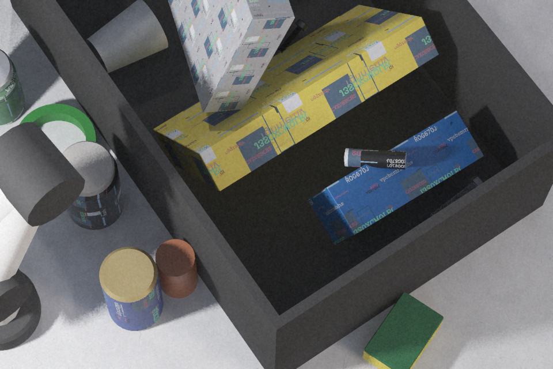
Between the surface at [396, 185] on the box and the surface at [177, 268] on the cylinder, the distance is 0.9 feet.
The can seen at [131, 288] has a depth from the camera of 5.8 feet.
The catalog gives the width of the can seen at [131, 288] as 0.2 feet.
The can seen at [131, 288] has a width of 0.2 feet.
